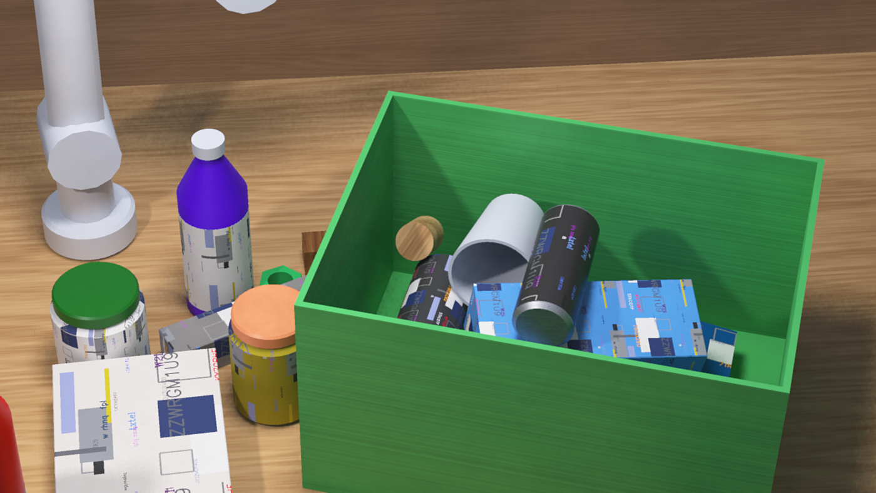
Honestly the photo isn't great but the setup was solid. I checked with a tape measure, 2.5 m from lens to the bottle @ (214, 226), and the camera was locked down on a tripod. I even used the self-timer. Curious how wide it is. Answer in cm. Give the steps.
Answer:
Distance from the camera = 250.0 cm (from the question)
Edges: (179, 224), (249, 218)
Span in the image = sqrt((249 - 179)^2 + (224 - 218)^2) = 70 px
Focal length ≈ 1960 px
Physical span = distance from the camera * span in the image / focal length = 250.0 * 70 / 1960 = 8.9 cm
